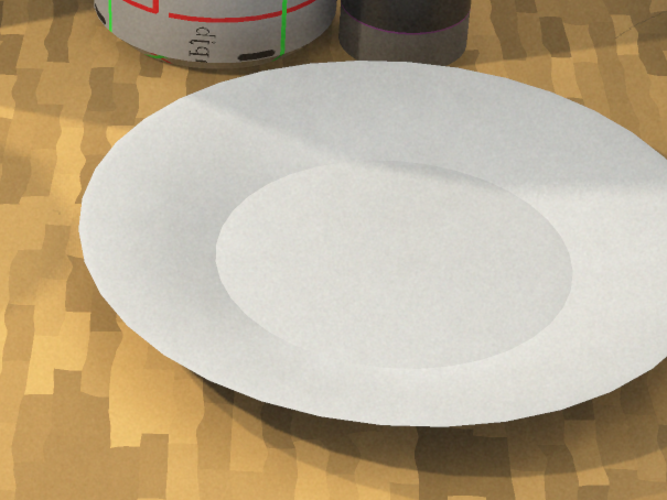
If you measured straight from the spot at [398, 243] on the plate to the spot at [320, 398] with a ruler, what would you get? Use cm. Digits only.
9.4

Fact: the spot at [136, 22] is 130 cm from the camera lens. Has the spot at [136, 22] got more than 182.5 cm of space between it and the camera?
no

